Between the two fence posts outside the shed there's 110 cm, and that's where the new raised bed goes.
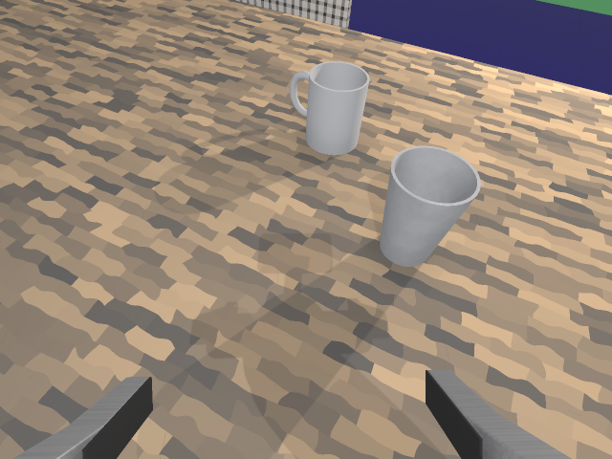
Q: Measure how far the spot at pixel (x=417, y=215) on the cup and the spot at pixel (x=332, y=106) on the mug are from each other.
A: 19.6 cm
